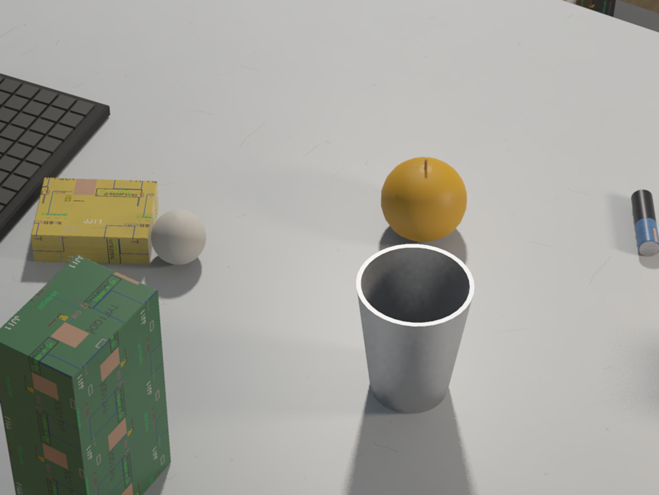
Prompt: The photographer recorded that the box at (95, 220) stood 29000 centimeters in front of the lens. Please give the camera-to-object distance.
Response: It looks closer to 144.1 centimeters, so I'd double-check that 29000 centimeters.

